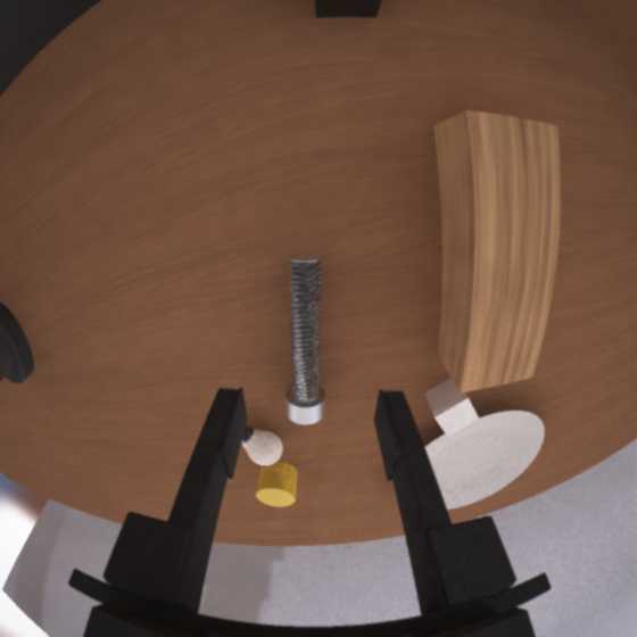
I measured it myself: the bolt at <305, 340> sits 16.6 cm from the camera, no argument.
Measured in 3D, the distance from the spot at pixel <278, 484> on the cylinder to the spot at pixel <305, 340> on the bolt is 14.6 cm.
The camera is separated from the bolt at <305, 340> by 16.6 cm.
